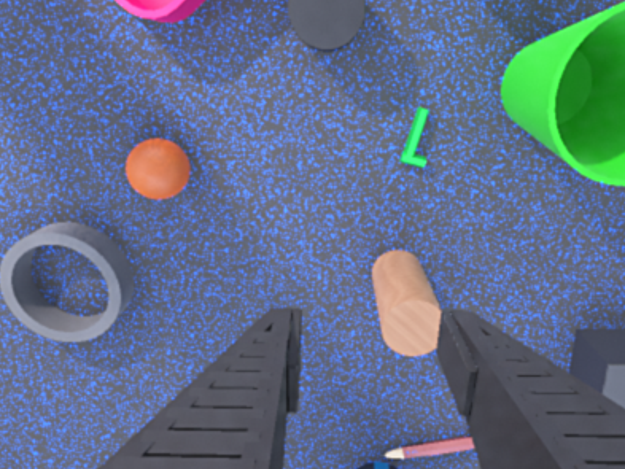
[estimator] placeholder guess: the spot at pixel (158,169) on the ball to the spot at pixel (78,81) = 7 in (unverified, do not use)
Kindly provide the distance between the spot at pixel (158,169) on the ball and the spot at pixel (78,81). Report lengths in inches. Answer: 3.8 in
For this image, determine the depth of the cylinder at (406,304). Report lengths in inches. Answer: 11.1 in
